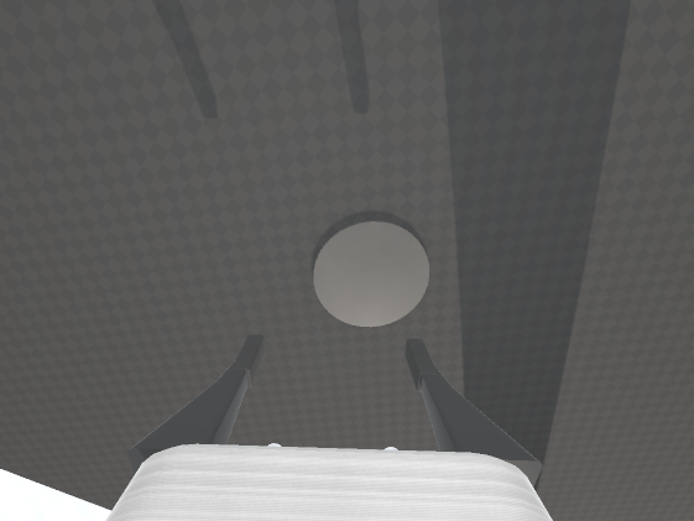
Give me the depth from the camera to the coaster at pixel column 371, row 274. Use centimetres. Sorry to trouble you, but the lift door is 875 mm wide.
21.7 centimeters.
